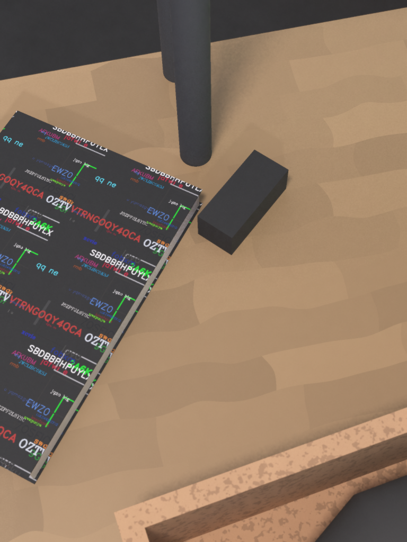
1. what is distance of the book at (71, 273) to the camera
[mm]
approx. 521 millimeters
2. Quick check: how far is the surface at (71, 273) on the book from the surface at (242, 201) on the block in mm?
approx. 115 millimeters
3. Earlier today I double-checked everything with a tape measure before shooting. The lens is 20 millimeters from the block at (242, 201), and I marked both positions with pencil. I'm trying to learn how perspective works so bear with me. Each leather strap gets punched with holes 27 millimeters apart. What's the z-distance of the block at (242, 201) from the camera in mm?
I think there's been a mix-up: it looks like 537 millimeters, not 20 millimeters.
